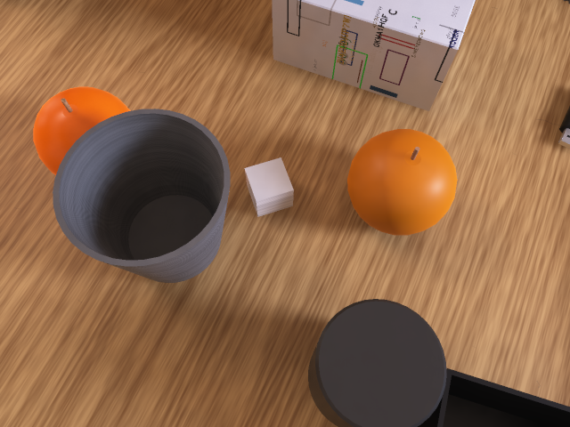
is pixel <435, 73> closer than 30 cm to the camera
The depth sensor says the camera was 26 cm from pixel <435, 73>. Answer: yes
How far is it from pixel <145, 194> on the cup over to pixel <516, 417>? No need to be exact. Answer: 21 cm
